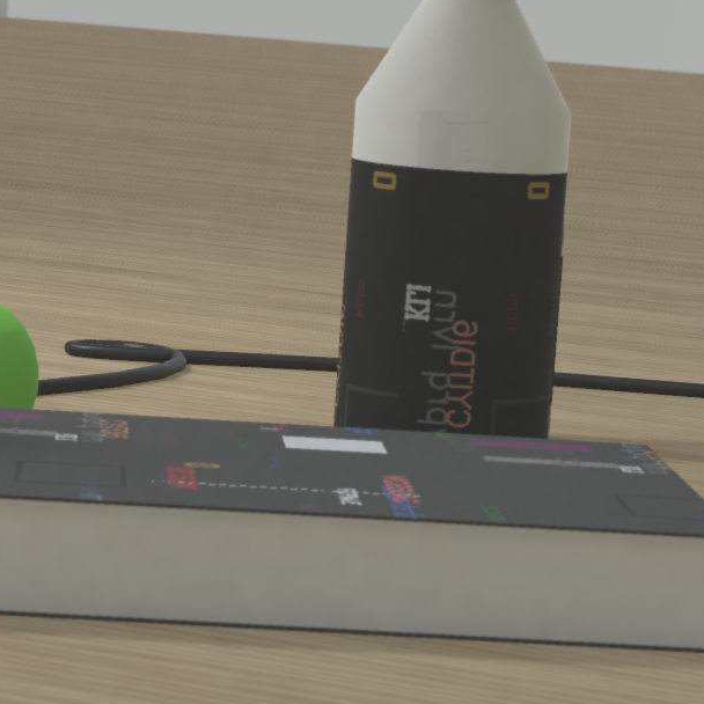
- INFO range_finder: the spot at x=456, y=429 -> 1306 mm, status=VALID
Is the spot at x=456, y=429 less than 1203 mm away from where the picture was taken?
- No.
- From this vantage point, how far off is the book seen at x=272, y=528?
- The book seen at x=272, y=528 sits 1075 mm from the camera.
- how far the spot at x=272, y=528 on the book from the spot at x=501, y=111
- A string stretched from the spot at x=272, y=528 on the book to the spot at x=501, y=111 would measure 275 mm.
